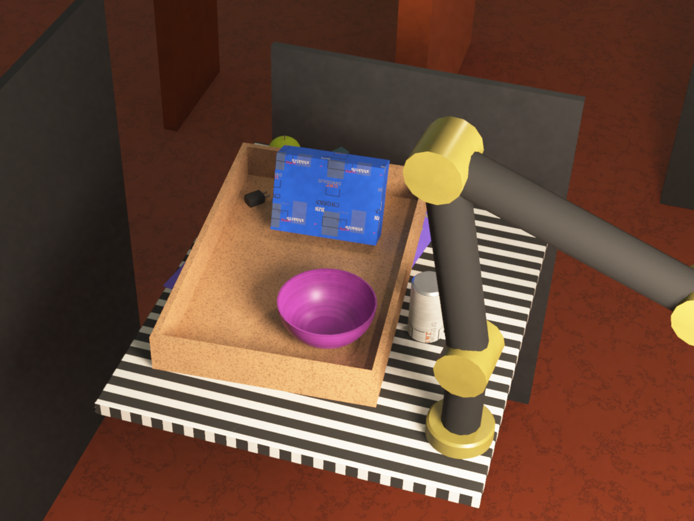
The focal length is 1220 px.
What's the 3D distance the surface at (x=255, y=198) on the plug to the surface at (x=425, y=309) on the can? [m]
It's about 0.51 m.
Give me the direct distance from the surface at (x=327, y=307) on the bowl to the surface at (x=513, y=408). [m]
Approximately 1.04 m.
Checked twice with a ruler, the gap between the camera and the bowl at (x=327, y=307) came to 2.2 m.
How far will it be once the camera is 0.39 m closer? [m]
That would be 1.81 m.
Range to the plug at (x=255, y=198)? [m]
It's 2.42 m away.
